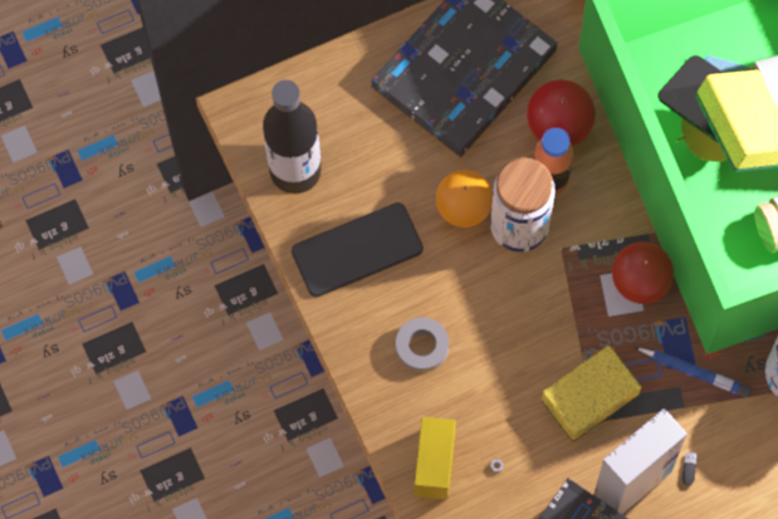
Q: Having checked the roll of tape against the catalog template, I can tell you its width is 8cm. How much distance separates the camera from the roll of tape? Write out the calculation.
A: Physical span: about 8.0 cm (from the question)
Opposite edges: (396, 345), (448, 345)
Span in the image = 448 - 396 = 52 px
Focal length: about 2580 px
Depth = focal length * physical span / span in the image = 2580 * 8.0 / 52 = 396.9 cm
